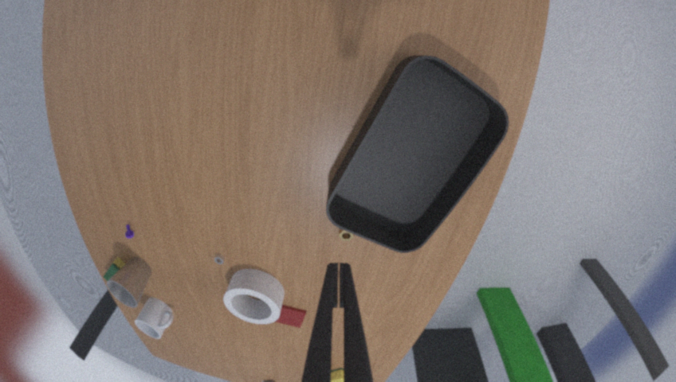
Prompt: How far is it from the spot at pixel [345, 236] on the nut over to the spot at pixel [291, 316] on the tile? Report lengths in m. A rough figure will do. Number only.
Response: 0.24

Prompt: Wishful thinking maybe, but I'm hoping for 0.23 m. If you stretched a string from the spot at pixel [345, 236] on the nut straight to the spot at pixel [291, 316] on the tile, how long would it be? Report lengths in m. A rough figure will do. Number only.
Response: 0.24

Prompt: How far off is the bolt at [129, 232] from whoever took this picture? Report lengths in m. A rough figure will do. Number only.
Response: 0.42

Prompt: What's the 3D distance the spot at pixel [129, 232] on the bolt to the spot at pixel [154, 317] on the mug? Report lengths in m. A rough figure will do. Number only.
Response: 0.23

